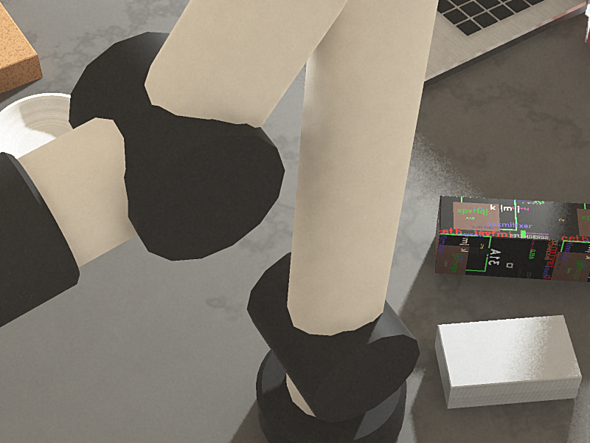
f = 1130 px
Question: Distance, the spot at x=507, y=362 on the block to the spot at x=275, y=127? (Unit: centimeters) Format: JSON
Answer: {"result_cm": 30.4}

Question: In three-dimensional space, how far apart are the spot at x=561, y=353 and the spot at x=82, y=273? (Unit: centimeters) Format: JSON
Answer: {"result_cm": 35.5}

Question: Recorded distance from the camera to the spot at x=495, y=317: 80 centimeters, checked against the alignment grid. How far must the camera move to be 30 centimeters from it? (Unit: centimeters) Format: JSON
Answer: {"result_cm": 50}

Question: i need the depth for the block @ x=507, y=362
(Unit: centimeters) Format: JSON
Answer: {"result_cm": 74.4}

